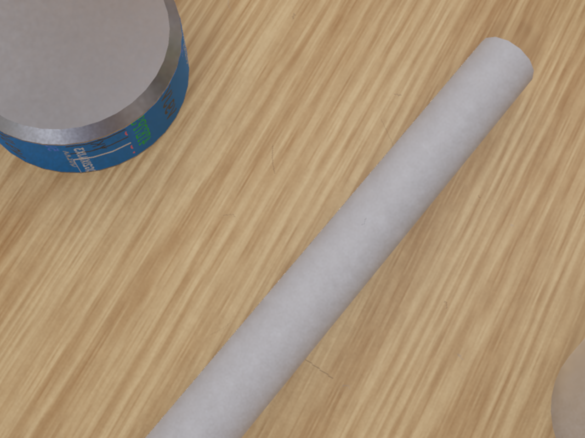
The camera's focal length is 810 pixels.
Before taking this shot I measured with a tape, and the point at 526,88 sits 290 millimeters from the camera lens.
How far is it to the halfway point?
145 millimeters.
